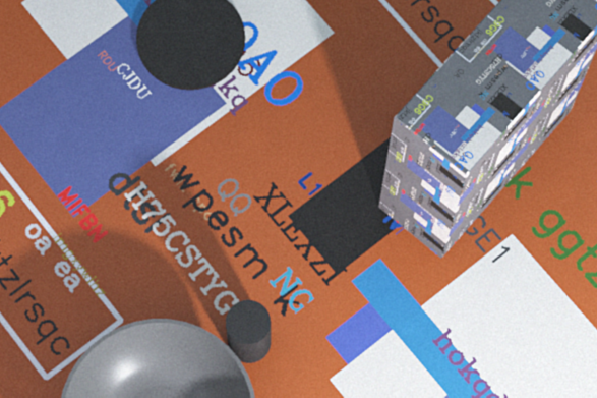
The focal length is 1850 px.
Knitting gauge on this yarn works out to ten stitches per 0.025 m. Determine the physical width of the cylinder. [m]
roughly 0.03 m
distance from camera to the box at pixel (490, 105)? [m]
roughly 1.25 m
